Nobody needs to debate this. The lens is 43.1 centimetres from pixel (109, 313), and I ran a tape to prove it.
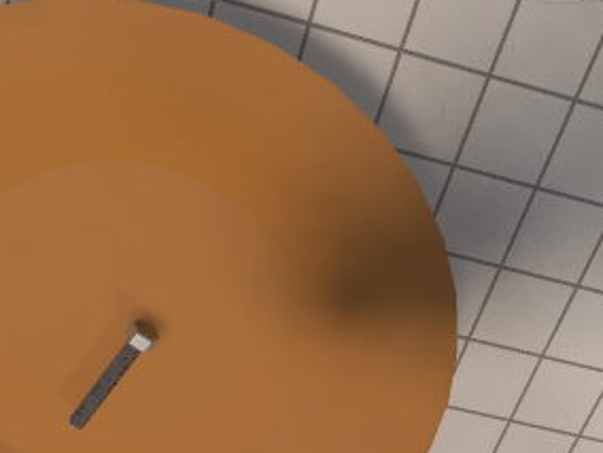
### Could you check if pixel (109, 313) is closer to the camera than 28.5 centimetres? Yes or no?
No

